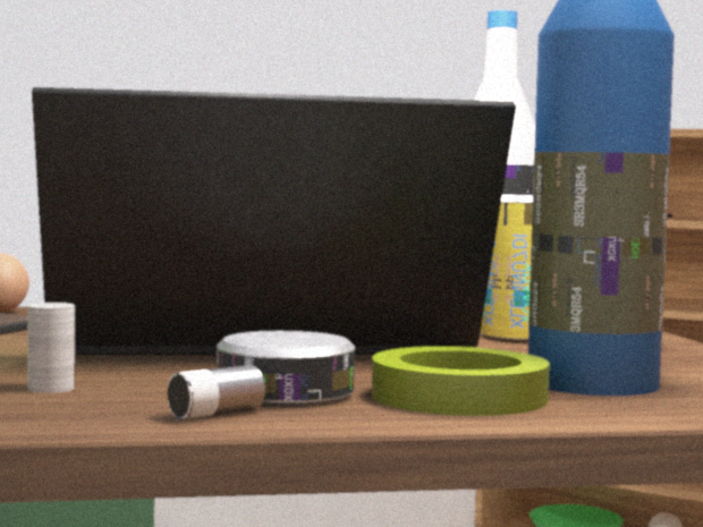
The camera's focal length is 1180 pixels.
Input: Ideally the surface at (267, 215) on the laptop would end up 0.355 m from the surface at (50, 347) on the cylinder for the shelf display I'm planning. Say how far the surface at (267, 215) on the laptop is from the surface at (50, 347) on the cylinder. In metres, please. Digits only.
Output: 0.186
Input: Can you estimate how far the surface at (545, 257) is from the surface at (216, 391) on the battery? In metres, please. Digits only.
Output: 0.243
